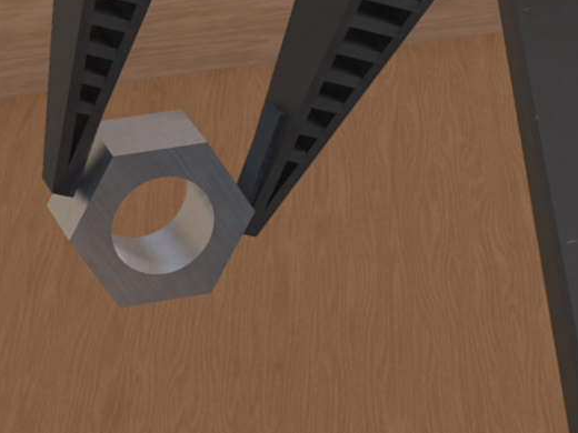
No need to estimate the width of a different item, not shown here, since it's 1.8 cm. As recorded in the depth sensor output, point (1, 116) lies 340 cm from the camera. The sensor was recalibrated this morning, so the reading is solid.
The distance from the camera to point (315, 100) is 62.7 cm.
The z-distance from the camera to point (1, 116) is 340 cm.
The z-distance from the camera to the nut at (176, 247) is 64.1 cm.
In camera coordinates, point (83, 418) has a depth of 258.3 cm.
